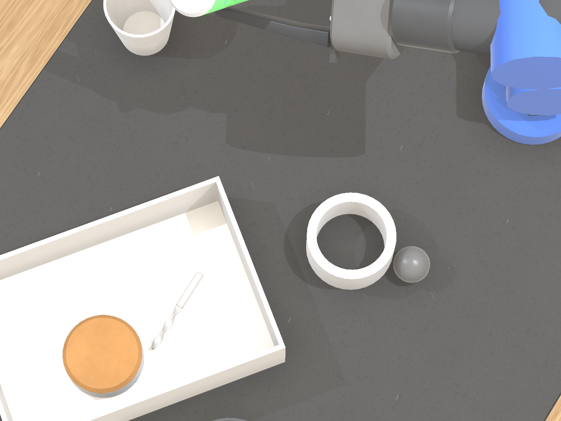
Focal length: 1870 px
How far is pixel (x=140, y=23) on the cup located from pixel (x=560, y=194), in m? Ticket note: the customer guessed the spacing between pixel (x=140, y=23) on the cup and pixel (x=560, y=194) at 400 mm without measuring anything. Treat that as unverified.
roughly 0.51 m
